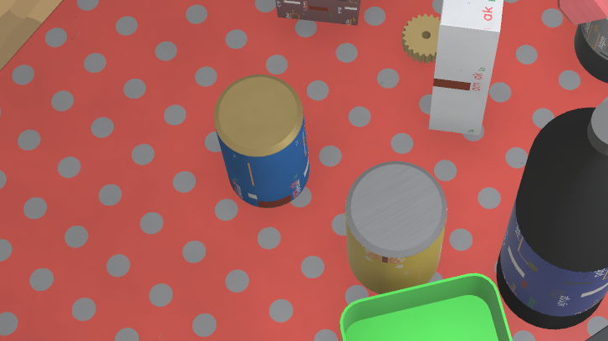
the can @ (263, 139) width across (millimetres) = 63
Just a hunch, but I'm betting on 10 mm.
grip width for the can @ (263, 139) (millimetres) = 63
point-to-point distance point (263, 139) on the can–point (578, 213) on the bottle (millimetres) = 260
